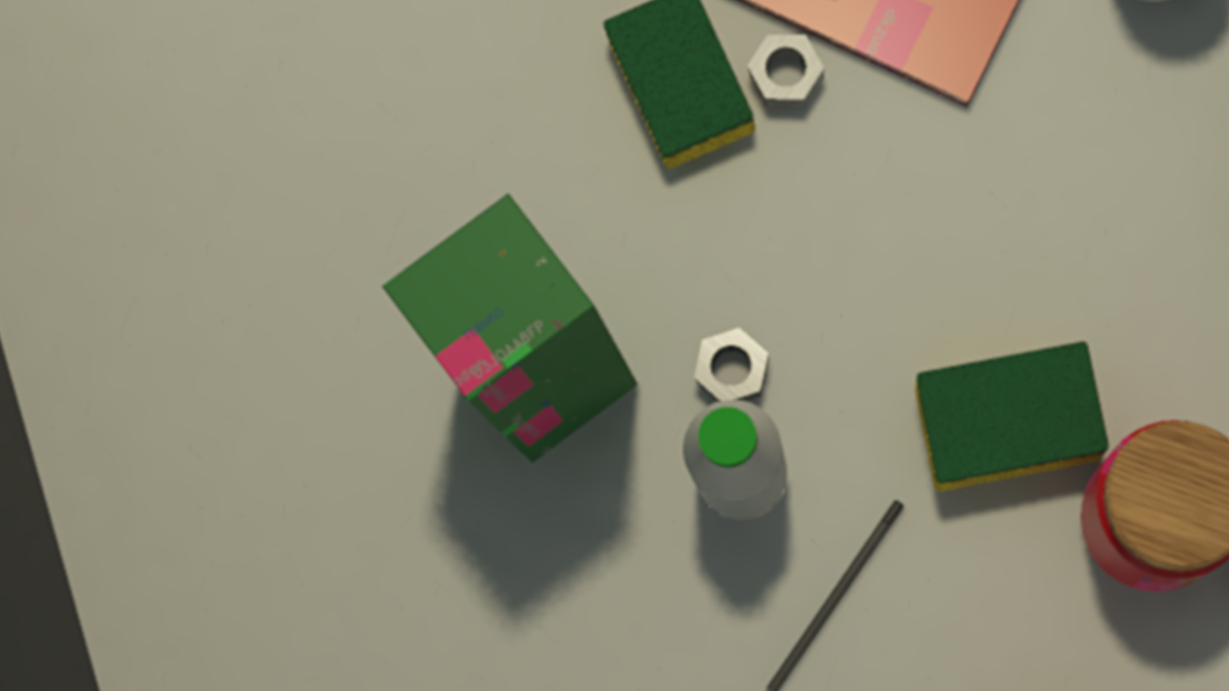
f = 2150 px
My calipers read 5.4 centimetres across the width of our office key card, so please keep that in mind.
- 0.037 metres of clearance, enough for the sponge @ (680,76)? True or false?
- False.
